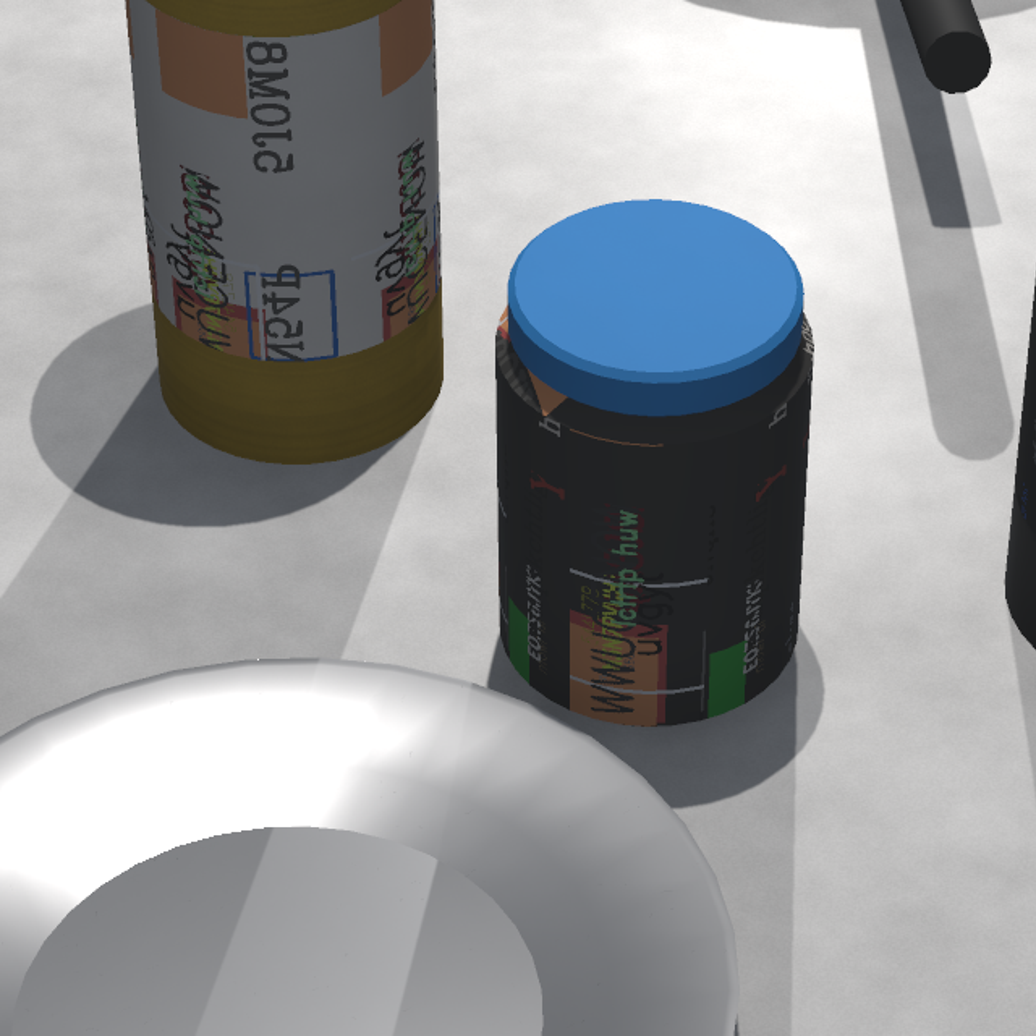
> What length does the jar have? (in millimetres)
roughly 147mm
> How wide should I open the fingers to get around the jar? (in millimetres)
roughly 84mm
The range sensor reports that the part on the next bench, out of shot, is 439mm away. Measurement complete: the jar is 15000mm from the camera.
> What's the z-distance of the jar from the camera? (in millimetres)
Roughly 1001mm. The 15000mm figure must have the wrong number or unit.
